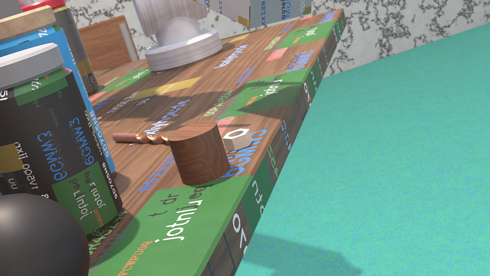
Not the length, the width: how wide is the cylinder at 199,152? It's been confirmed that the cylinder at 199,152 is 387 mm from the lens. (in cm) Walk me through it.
Distance from the camera ≈ 38.7 cm (your figure)
Edge pixels: (175, 161), (223, 145)
Apparent size = √((223 − 175)² + (161 − 145)²) = 51 px
Focal length ≈ 610 px
True size = distance from the camera × apparent size / focal length = 38.7 × 51 / 610 = 3.2 cm
